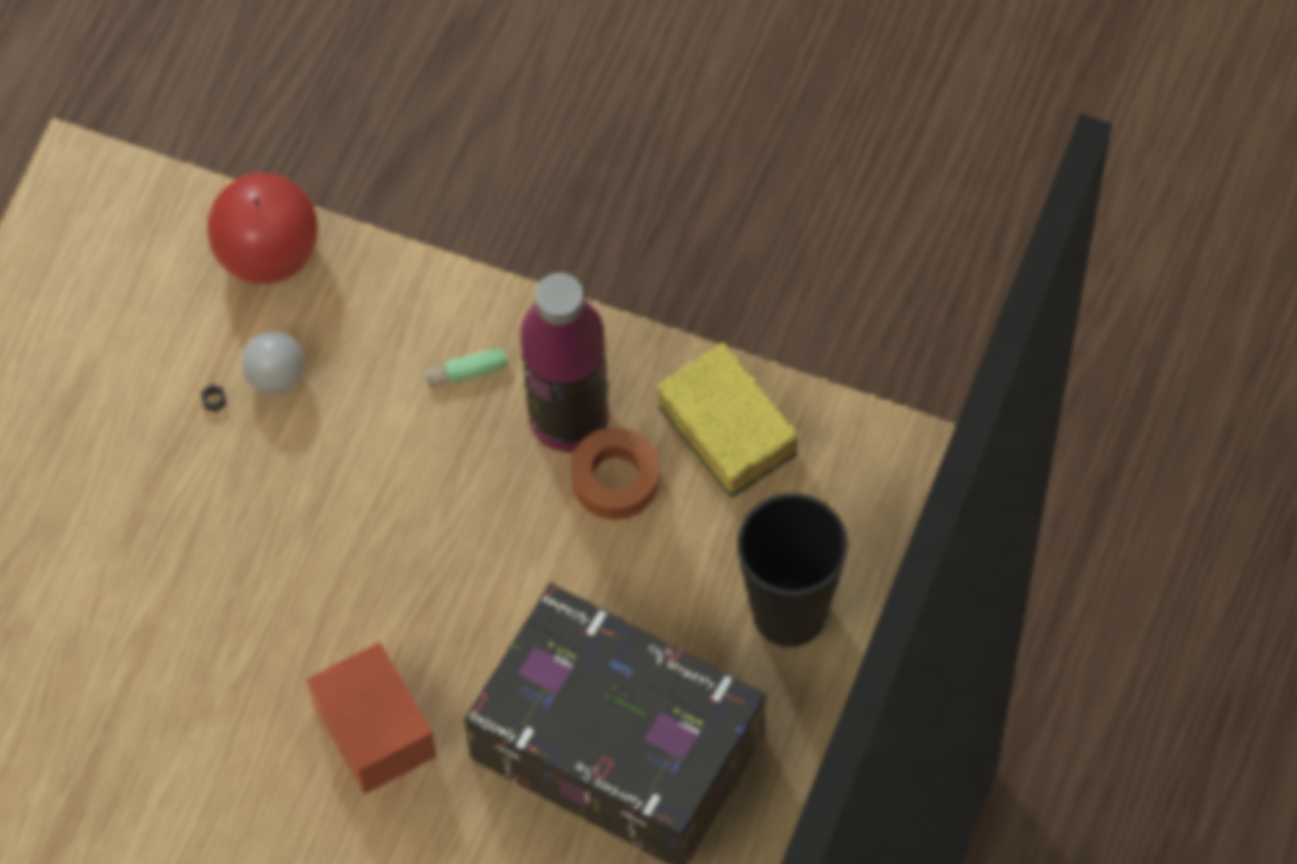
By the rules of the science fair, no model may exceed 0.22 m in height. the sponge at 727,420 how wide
roughly 0.06 m

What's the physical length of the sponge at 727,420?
roughly 0.09 m

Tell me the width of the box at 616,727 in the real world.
roughly 0.17 m

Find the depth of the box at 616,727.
roughly 2.6 m

